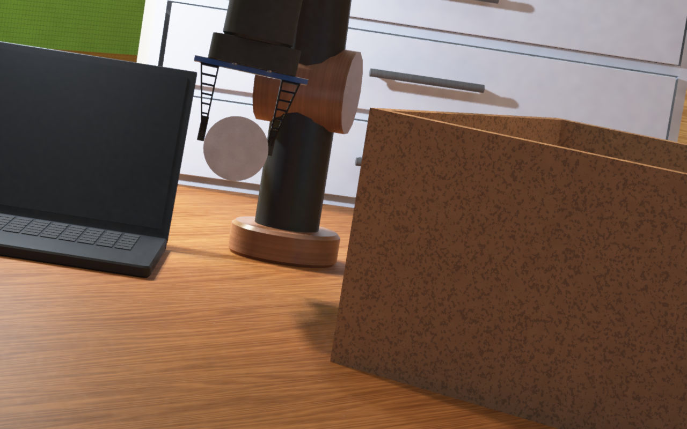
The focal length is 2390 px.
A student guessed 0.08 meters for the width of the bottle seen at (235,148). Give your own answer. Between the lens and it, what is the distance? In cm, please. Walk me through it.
Real span ≈ 5.9 cm
Edges: (203, 148), (268, 148)
Apparent span = 268 - 203 = 65 px
Distance from the camera = focal length × real span / apparent span = 2390 × 5.9 / 65 = 216.9 cm
